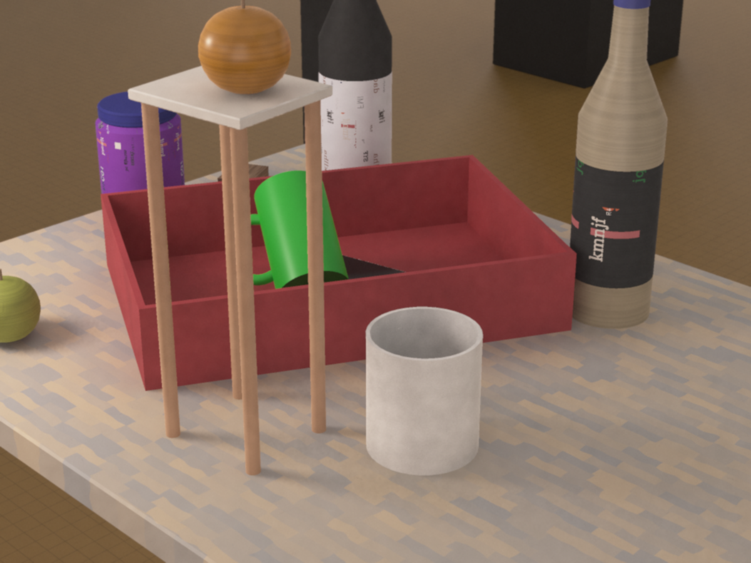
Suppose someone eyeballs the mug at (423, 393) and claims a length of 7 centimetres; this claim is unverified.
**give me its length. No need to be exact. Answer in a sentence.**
The span of the mug at (423, 393) along its longest direction is 13 centimetres.

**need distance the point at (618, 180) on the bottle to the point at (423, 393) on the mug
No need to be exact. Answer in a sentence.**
The vector from the point at (618, 180) on the bottle to the point at (423, 393) on the mug has a length of 30 centimetres.

